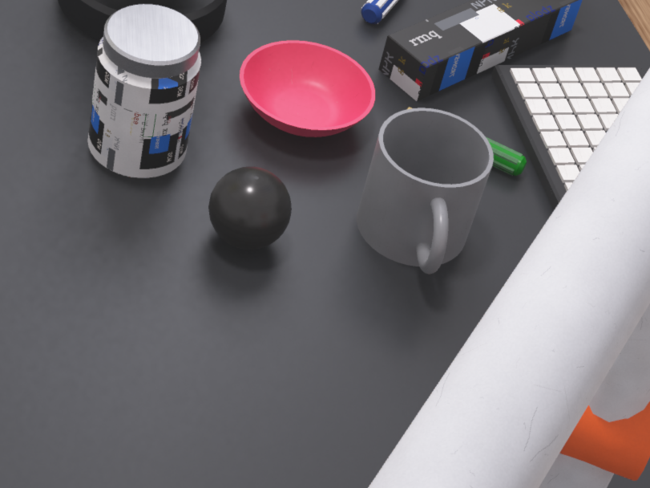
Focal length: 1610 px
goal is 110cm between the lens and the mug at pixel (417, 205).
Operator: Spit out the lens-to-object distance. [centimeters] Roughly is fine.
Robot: 109cm
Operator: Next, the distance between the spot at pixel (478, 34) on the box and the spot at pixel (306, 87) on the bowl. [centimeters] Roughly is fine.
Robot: 15cm
